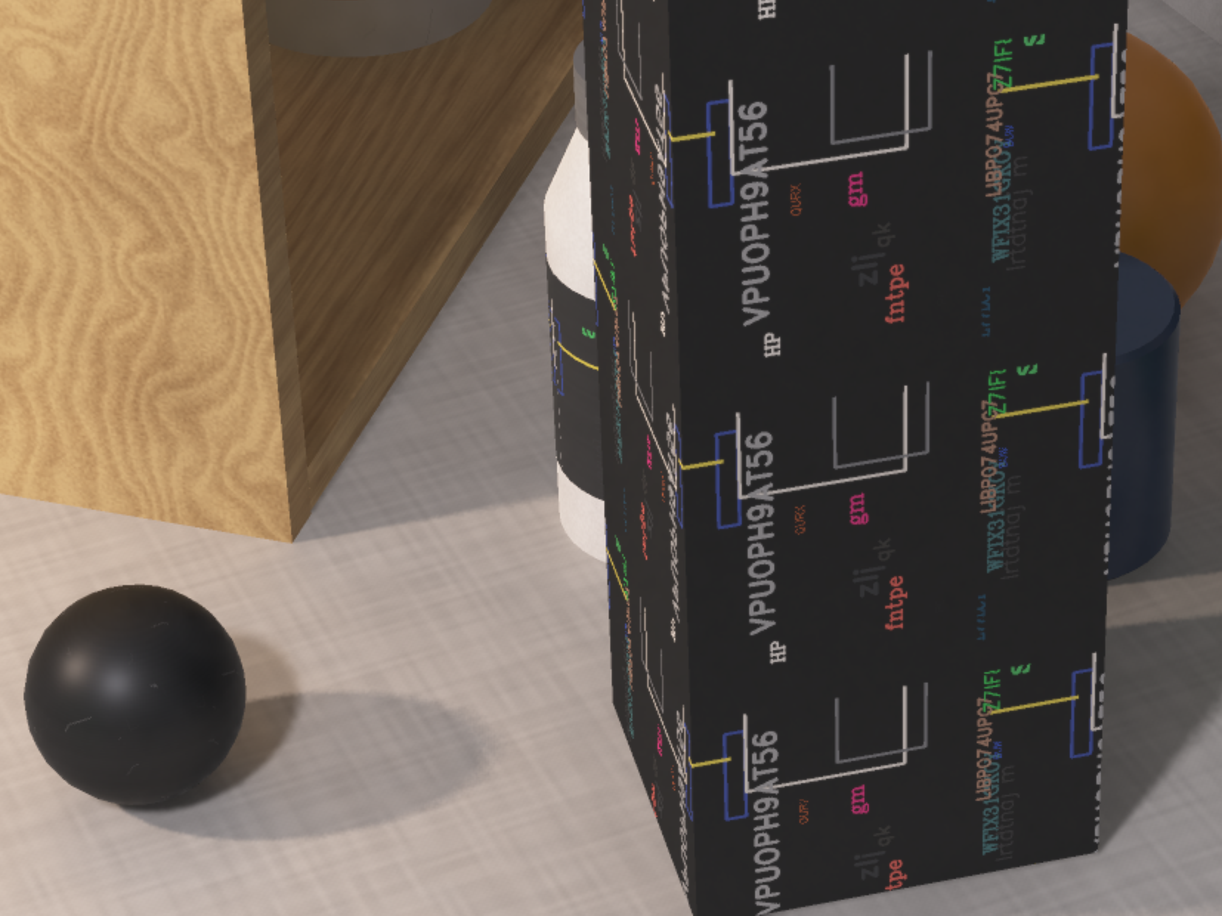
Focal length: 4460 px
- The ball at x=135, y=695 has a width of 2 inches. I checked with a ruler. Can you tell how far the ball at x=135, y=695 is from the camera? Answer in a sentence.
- The camera sees the ball at x=135, y=695 at a depth of 40.5 inches.
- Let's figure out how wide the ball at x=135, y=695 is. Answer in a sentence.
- The width across the ball at x=135, y=695 works out to 2 inches.
